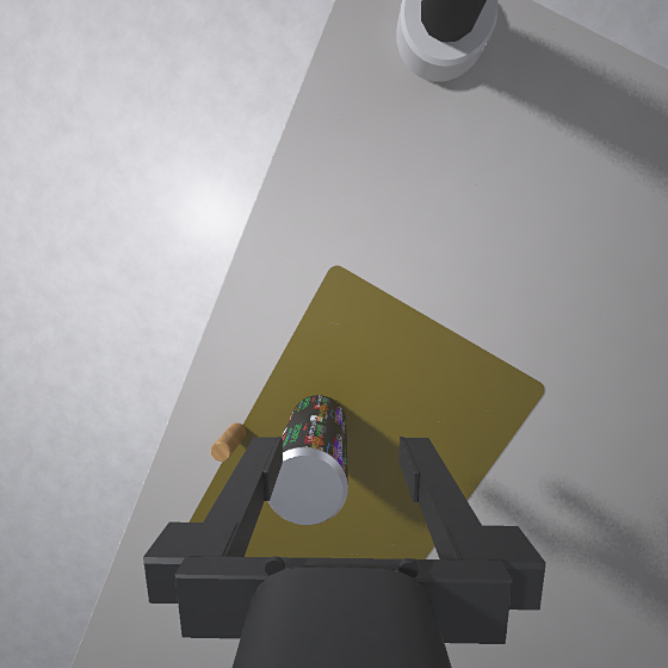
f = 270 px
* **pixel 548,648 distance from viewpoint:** 36.3 cm.
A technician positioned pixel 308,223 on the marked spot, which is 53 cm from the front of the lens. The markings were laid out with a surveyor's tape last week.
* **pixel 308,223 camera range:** 53 cm.
